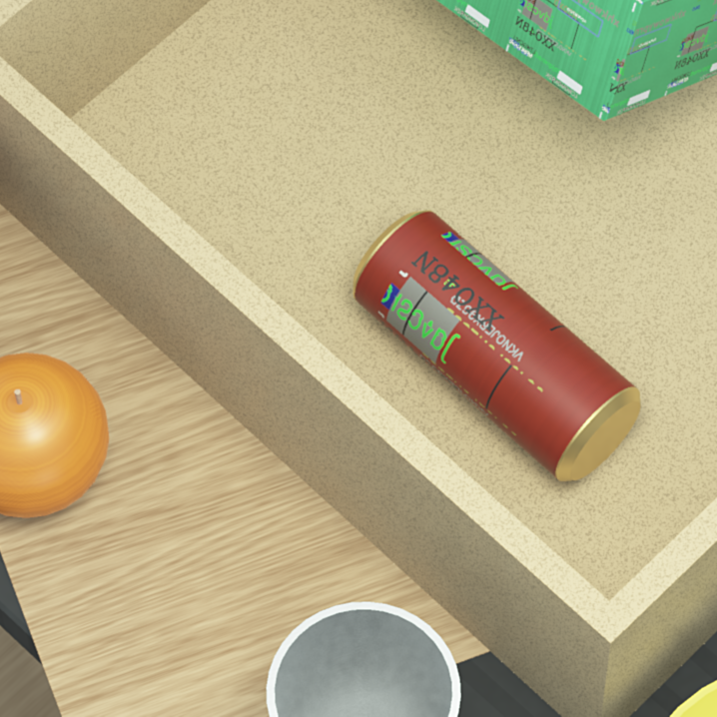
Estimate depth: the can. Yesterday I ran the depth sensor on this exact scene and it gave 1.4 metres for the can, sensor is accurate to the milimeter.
1.4 metres
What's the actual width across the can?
0.04 metres
